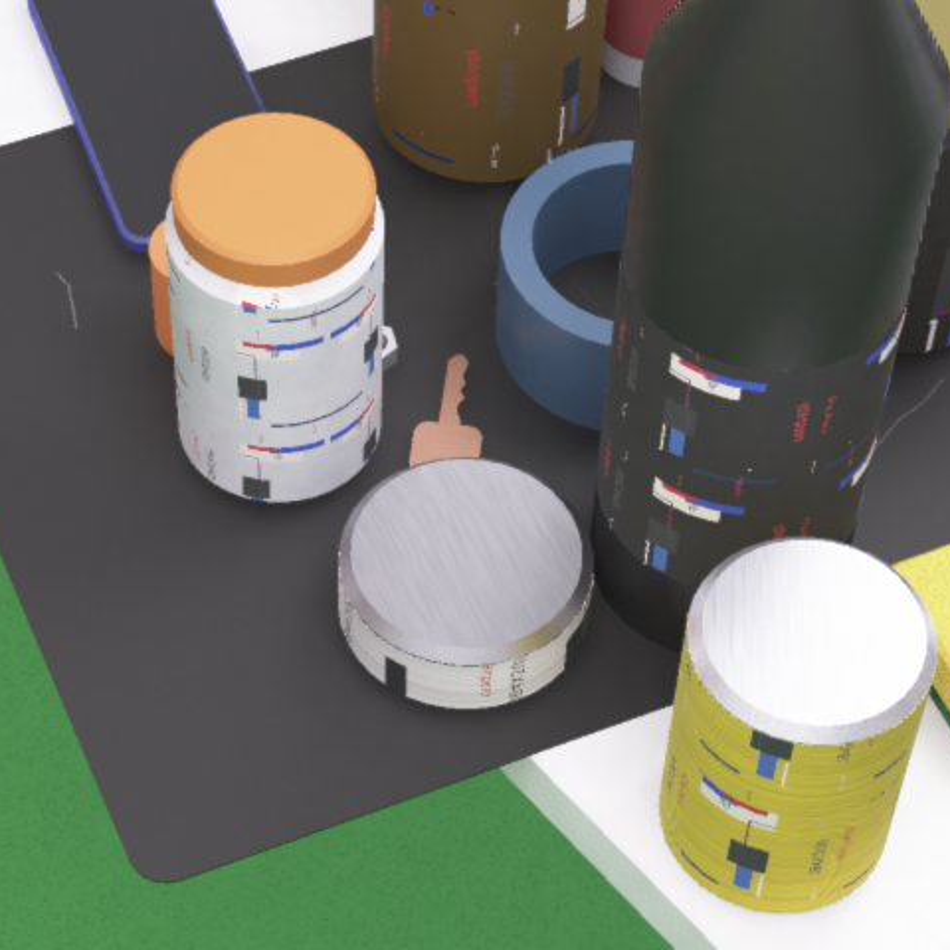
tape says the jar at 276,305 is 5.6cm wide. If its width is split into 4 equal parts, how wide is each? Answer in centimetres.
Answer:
Going by the figure you gave, it's 1.4cm.
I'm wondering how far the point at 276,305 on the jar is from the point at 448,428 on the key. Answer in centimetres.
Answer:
Straight-line distance, the point at 448,428 on the key to the point at 276,305 on the jar: 10.2cm.
